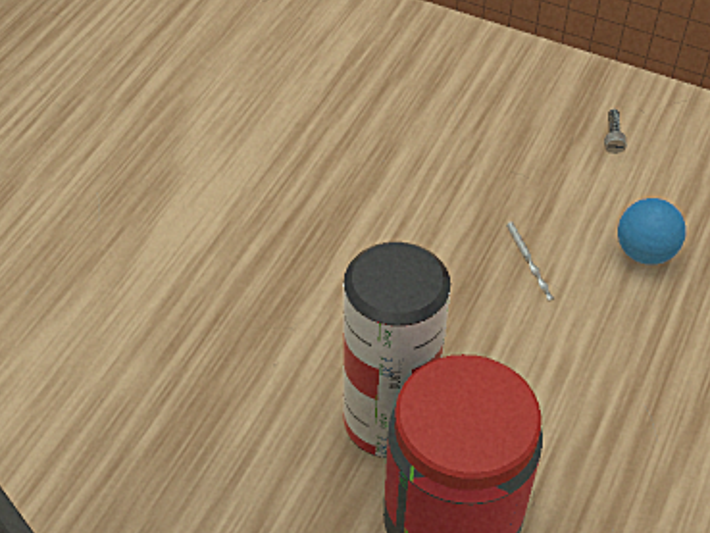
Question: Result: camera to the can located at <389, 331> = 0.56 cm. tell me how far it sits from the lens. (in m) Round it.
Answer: I think there's been a mix-up: it looks like 0.56m, not 0.56 cm.

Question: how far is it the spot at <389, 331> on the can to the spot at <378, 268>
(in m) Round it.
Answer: 0.03m

